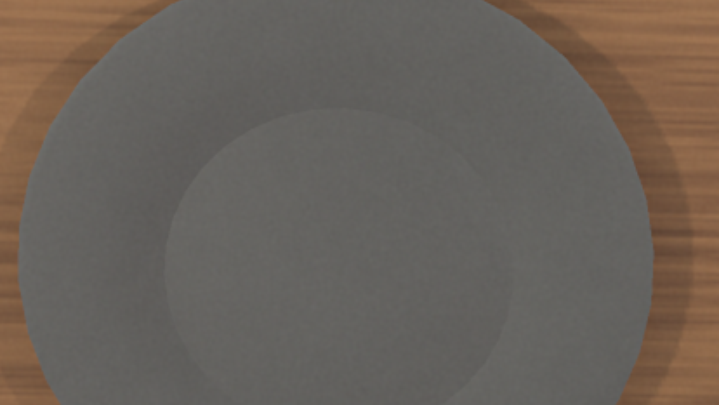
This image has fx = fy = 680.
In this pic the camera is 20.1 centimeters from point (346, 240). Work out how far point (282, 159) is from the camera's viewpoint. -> Approx. 19.4 centimeters.
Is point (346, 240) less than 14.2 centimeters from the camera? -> No.
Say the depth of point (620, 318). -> Approx. 19.7 centimeters.
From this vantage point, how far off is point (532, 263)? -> Approx. 19.9 centimeters.
